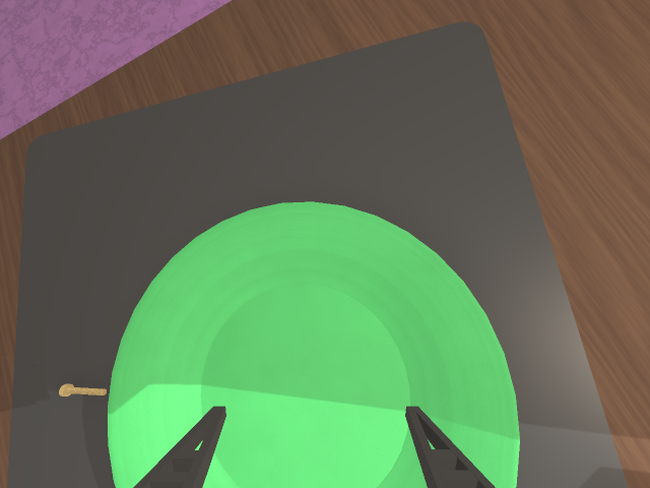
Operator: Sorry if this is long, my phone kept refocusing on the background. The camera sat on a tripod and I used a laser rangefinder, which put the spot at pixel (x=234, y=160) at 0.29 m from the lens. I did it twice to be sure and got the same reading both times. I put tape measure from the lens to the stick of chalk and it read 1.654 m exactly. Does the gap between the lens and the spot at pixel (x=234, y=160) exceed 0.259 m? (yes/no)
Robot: yes
